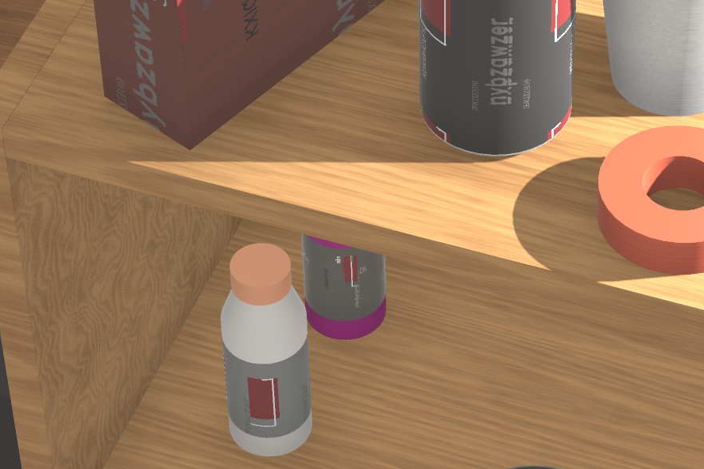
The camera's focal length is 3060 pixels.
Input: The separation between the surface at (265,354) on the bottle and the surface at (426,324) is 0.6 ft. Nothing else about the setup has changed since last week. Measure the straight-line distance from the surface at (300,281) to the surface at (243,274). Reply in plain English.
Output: The surface at (300,281) and the surface at (243,274) are 0.7 ft apart.
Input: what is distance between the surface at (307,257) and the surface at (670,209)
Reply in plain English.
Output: The surface at (307,257) and the surface at (670,209) are 1.5 ft apart.
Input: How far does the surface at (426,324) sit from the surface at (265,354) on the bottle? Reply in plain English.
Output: The Euclidean distance from the surface at (265,354) on the bottle to the surface at (426,324) measures 0.6 ft.
